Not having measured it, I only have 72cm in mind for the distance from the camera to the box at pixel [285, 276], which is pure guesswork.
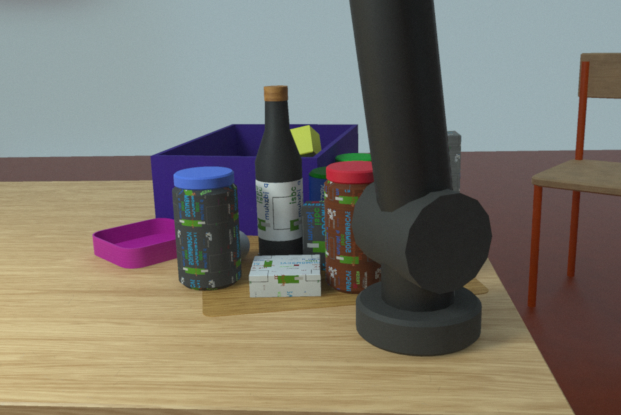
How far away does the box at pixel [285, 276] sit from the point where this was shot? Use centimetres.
Around 77.1cm.
